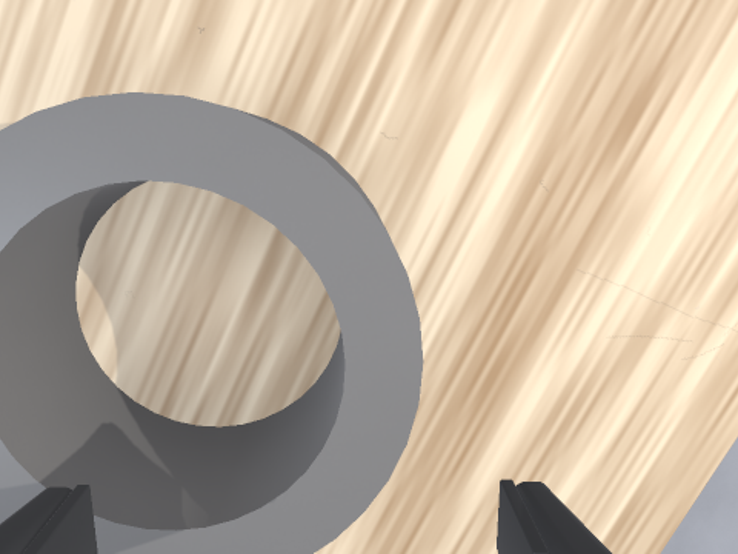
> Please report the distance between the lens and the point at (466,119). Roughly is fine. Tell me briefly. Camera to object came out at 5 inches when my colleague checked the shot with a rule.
5 inches from the camera.
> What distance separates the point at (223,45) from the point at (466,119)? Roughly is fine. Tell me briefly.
I get 2 inches.
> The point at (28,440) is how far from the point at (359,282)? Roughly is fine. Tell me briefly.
Straight line: 3 inches.
